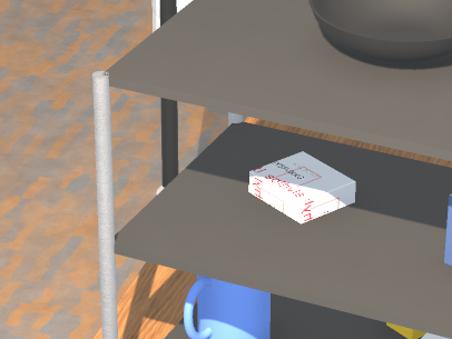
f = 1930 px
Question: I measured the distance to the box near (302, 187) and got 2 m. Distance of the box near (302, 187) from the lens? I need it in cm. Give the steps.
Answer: Depth: about 200.0 cm, as given
There's nothing to calculate: the depth is 200.0 cm.
